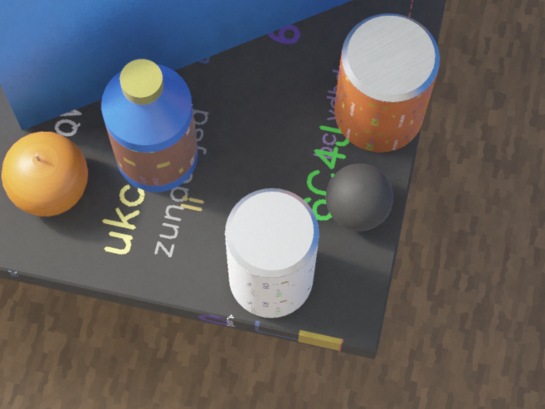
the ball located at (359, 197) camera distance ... 961 mm
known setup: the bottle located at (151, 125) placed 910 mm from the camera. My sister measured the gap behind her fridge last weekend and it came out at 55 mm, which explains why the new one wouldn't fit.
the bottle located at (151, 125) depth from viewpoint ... 910 mm
